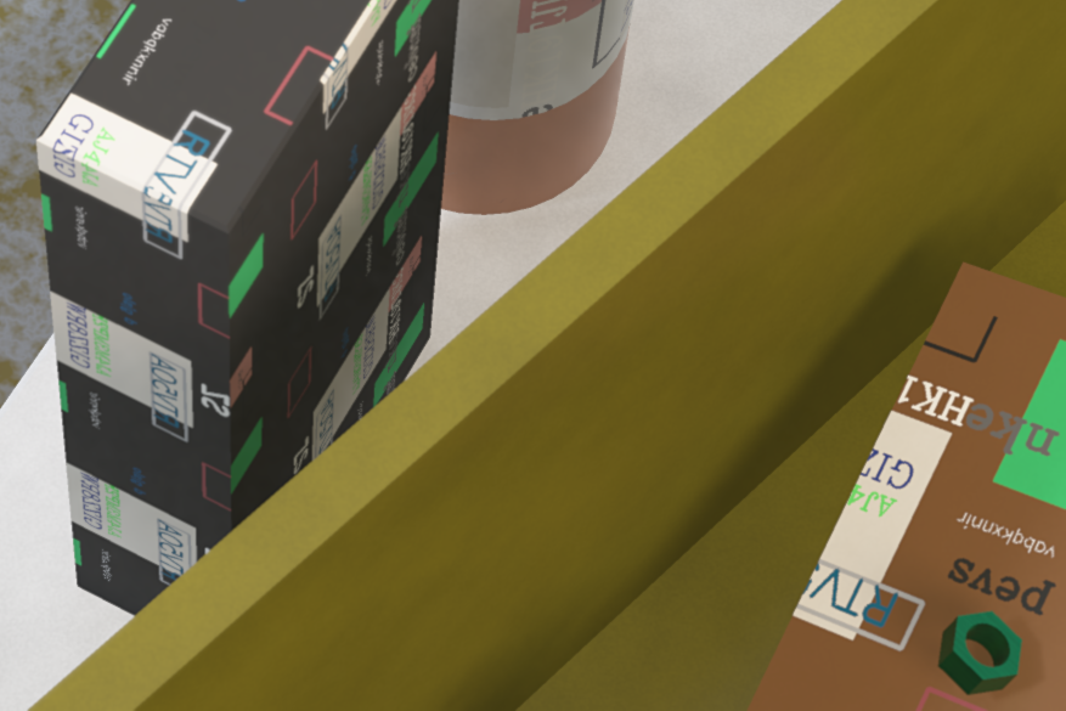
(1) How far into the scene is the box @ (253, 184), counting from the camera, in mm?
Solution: 647 mm
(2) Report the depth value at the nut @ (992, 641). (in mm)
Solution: 724 mm
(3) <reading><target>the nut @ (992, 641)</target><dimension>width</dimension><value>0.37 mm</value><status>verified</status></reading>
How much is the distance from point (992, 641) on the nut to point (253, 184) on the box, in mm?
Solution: 175 mm
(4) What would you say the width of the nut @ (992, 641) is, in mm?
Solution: That 0.37 mm doesn't fit this picture. I'd estimate 15 mm.
